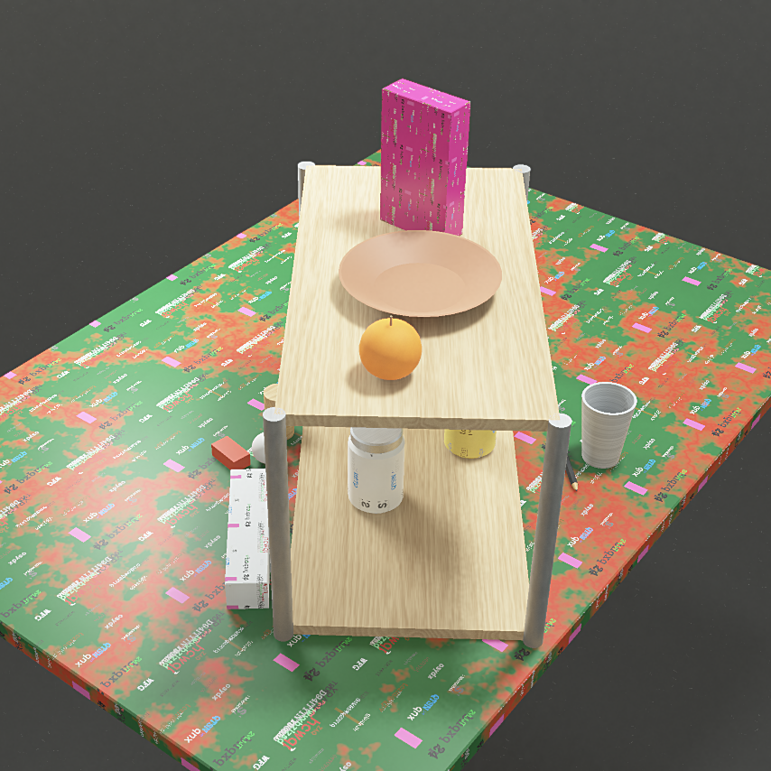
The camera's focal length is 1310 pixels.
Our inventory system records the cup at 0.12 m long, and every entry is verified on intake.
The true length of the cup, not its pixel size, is 0.12 m.
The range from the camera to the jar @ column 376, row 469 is 1.71 m.
